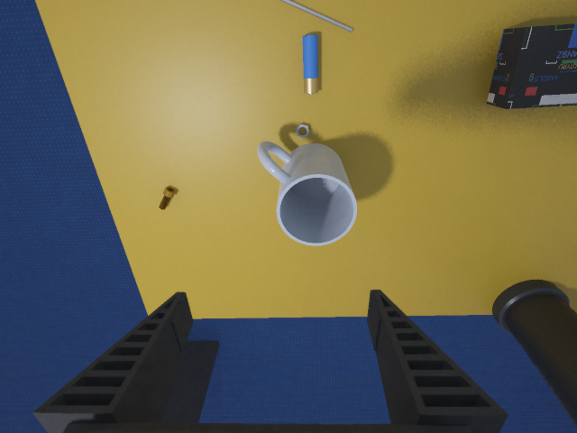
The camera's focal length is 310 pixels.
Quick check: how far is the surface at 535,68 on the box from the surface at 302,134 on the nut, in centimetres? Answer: 21.4
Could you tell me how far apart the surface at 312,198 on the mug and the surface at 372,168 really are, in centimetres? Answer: 7.7
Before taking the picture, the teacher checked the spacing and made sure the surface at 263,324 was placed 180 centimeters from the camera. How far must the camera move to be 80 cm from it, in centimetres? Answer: 100
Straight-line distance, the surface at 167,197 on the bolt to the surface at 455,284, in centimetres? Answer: 40.6
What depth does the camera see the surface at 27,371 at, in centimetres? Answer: 207.4
